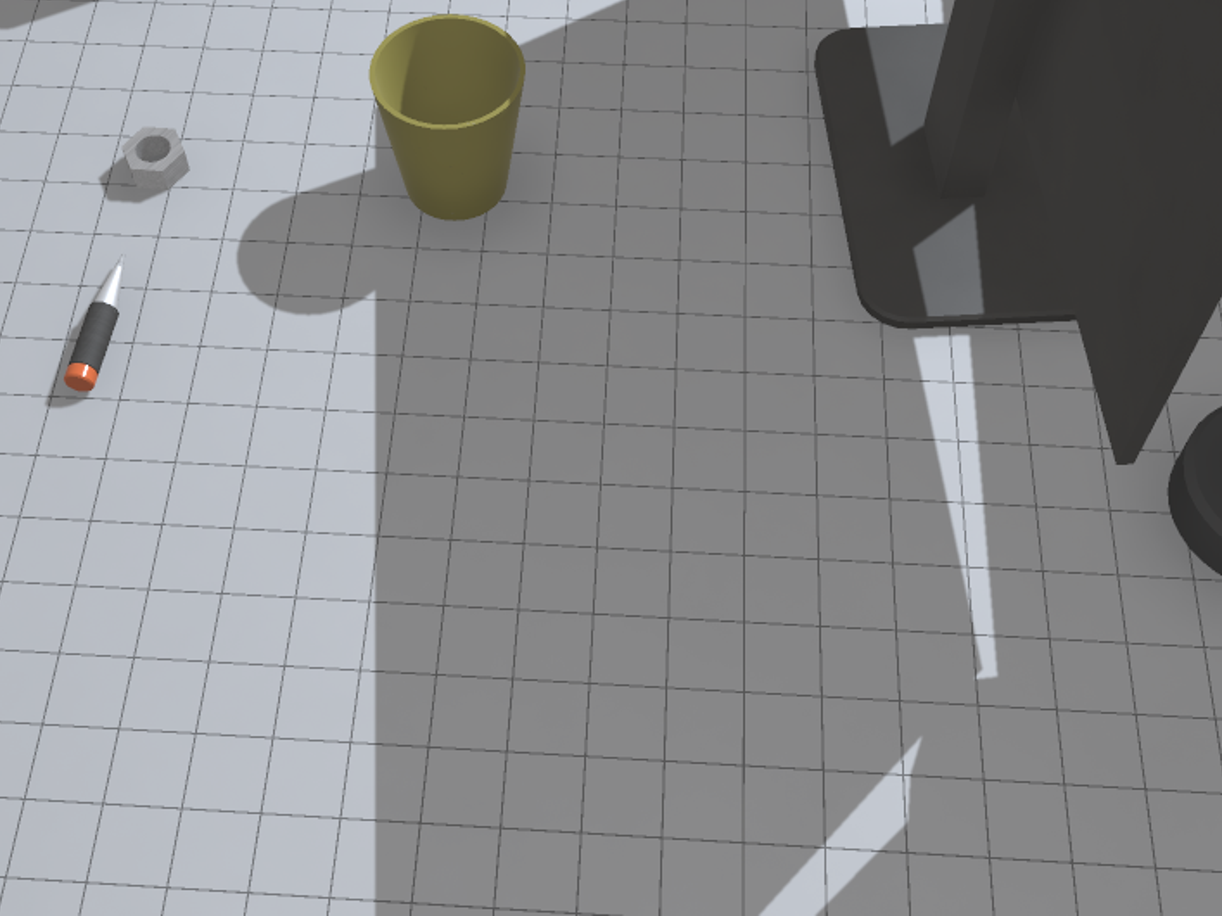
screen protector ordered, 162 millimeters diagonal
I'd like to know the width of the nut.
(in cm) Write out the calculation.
Depth ≈ 99.3 cm
Endpoints: (130, 168), (182, 147)
Apparent span = √((182 - 130)² + (168 - 147)²) = 56 px
Focal length ≈ 1740 px
Real span = depth · apparent span / focal length = 99.3 · 56 / 1740 = 3.2 cm
